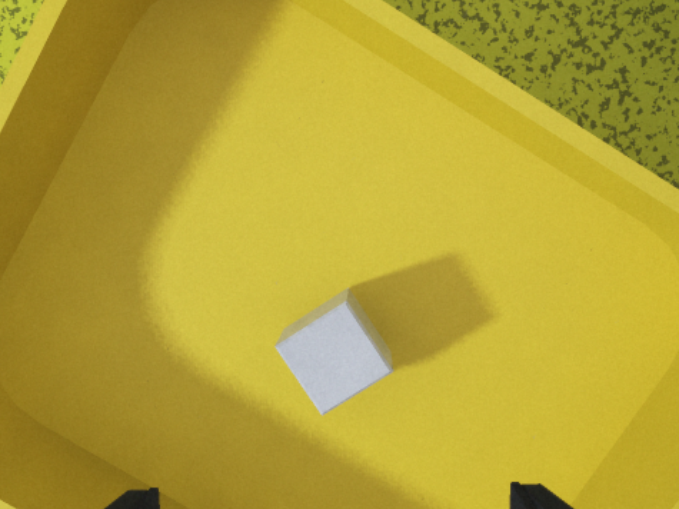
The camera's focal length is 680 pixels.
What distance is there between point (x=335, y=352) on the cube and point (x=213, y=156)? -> roughly 9.2 cm
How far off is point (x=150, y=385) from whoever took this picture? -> roughly 28.3 cm
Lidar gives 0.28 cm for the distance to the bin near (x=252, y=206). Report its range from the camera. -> That 0.28 cm doesn't fit this picture. I'd estimate 27.3 cm.
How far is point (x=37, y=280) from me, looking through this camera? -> roughly 27.9 cm
